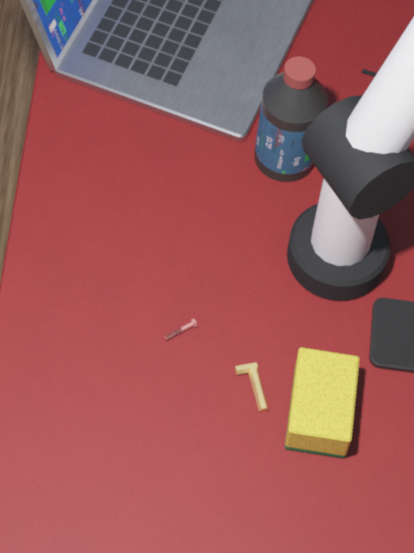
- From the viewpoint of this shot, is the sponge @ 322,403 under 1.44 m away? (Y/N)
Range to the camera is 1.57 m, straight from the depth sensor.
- N
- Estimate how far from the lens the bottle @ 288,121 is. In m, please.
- 1.67 m
